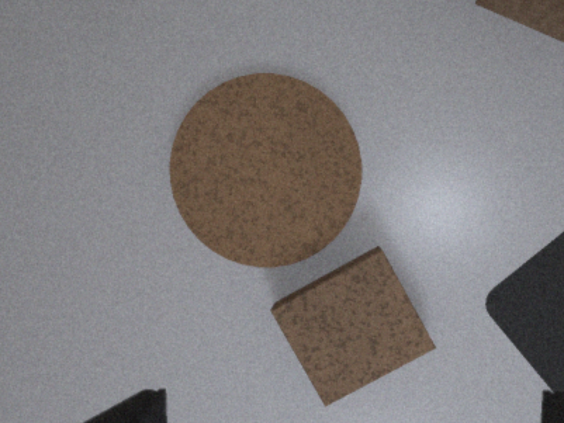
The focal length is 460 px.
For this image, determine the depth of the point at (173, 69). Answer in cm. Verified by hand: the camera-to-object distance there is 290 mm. Depth: 29 cm.
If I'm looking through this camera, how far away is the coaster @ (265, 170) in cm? The depth is 28 cm.
